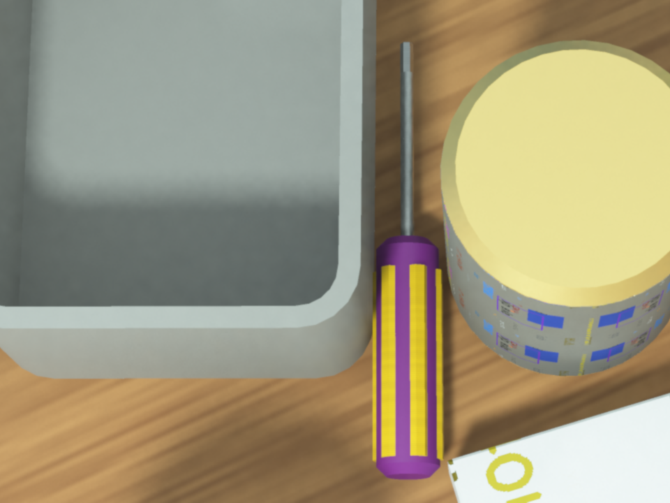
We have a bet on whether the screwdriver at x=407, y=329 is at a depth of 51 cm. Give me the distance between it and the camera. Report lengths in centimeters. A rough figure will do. 70 cm
